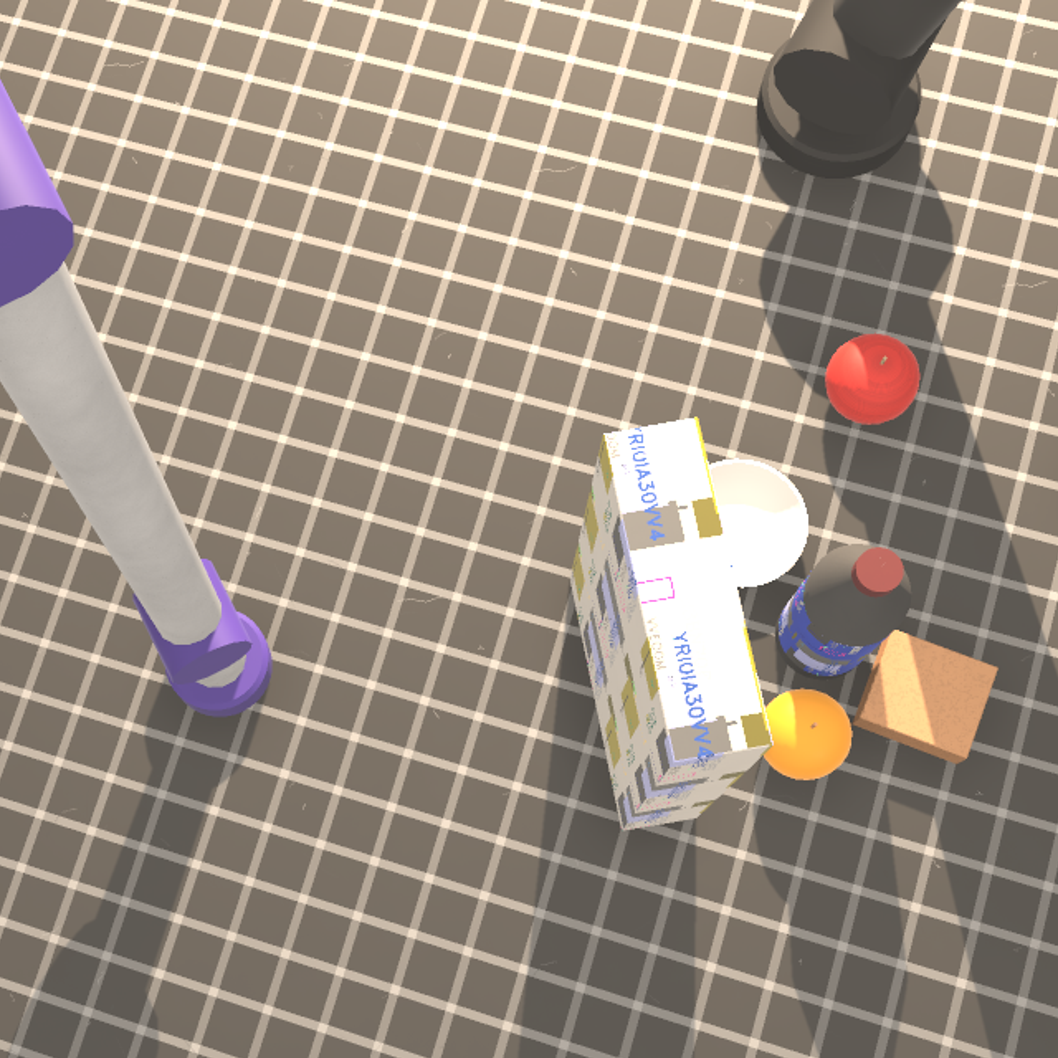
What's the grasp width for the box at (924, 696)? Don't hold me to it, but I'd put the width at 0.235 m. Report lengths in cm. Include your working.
Distance ~ 122.4 cm
Endpoints: (871, 676), (981, 717)
Size in the image = sqrt((981 - 871)**2 + (717 - 676)**2) = 117 px
Focal length ~ 1690 px
Real size = distance * size in the image / focal length = 122.4 * 117 / 1690 = 8.5 cm
